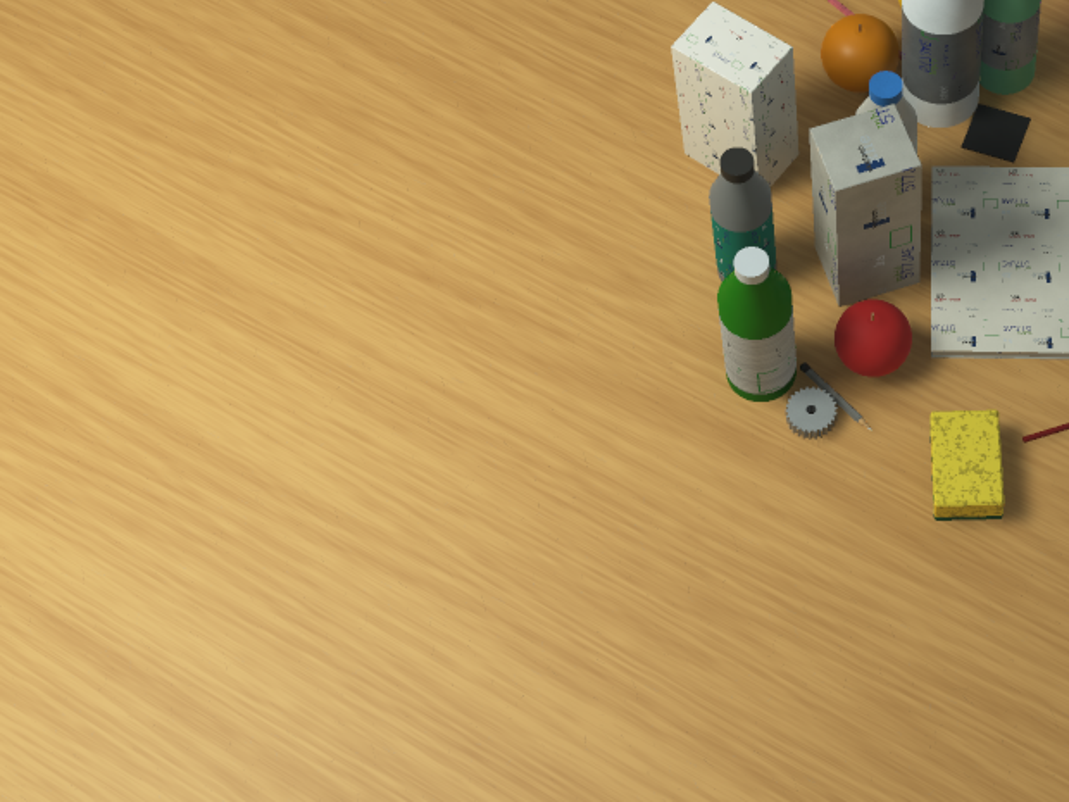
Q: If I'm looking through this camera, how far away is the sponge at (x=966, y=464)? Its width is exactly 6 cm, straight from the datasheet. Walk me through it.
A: Real span = 6.0 cm (your figure)
Edges: (931, 466), (1000, 463)
Span in the image = √((1000 − 931)² + (466 − 463)²) = 69 px
Focal length ≈ 2430 px
Distance from the camera = focal length × real span ÷ span in the image = 2430 × 6.0 ÷ 69 = 211.3 cm
